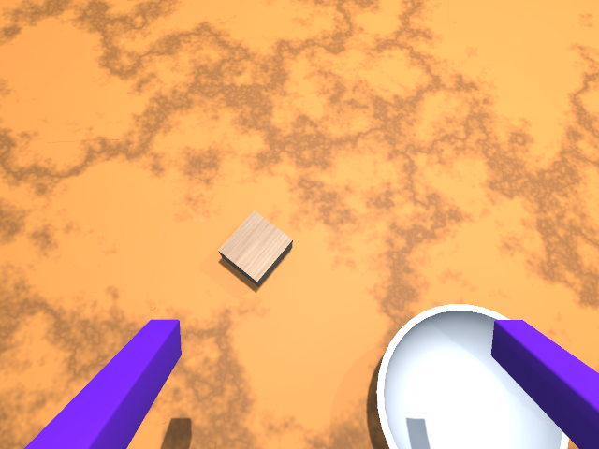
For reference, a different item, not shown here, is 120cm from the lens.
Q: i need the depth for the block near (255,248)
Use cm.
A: Approximately 20.4 cm
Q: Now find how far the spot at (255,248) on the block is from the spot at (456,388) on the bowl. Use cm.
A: Approximately 12.2 cm
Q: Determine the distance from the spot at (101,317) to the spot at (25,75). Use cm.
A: Approximately 17.3 cm
